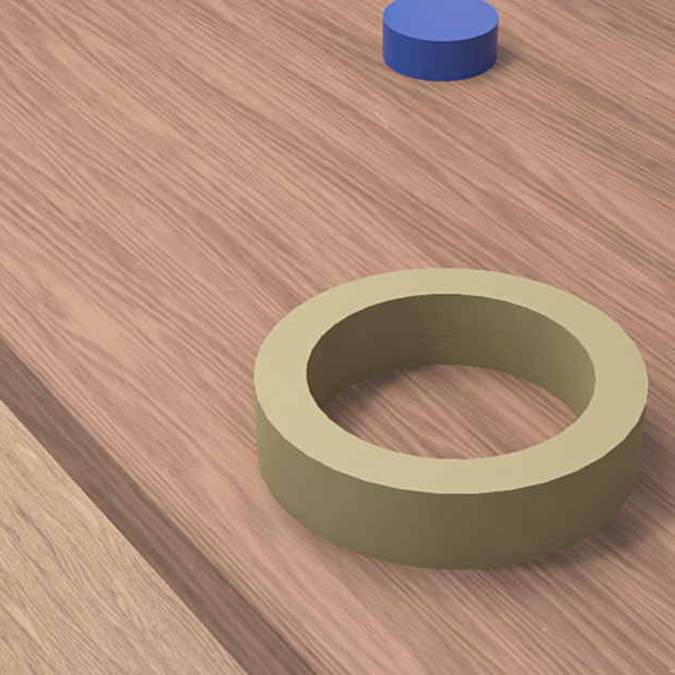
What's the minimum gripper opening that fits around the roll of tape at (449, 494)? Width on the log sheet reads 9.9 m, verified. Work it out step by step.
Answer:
9.9 m can't be right, so I'll go by the picture.
Depth ≈ 48.9 cm
Endpoints: (255, 418), (644, 418)
Span in pixels = 644 − 255 = 389 px
Focal length ≈ 1920 px
Physical span = depth × span in pixels ÷ focal length = 48.9 × 389 ÷ 1920 = 9.9 cm
